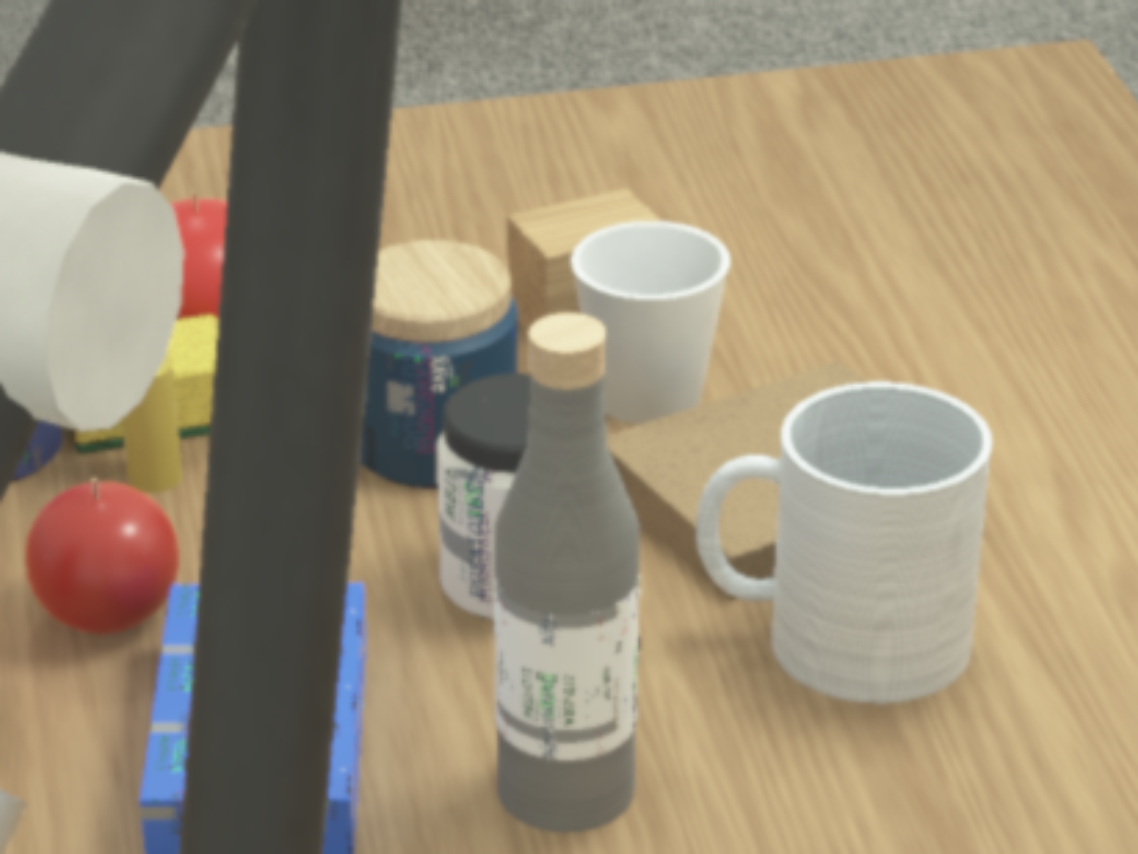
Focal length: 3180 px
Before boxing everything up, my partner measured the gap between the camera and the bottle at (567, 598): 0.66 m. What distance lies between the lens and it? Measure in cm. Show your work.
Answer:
Distance from the camera = 66.0 cm, as given
Answer: 66.0 cm
